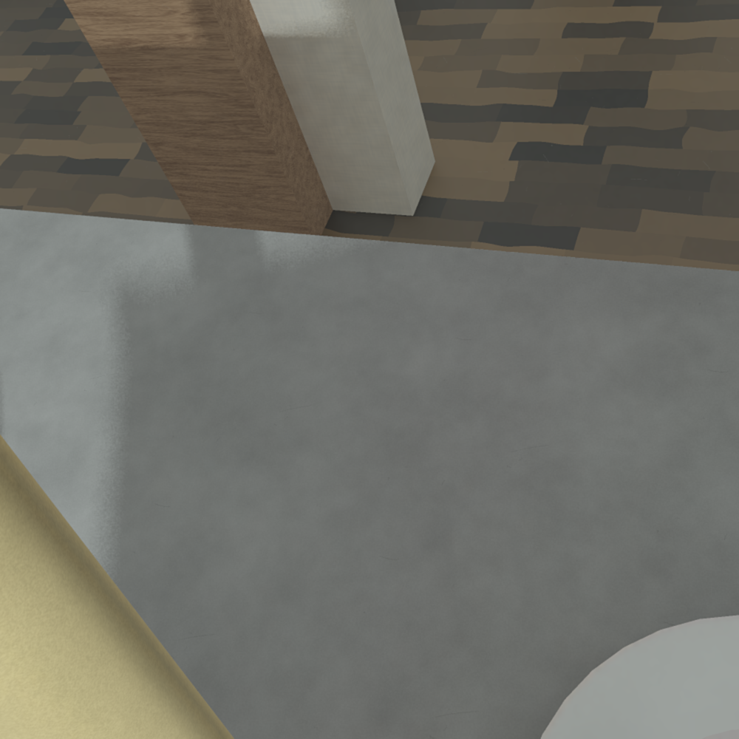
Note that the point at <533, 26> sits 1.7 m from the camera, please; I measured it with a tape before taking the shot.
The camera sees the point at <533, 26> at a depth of 1.7 m.
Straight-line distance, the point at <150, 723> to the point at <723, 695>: 0.247 m.
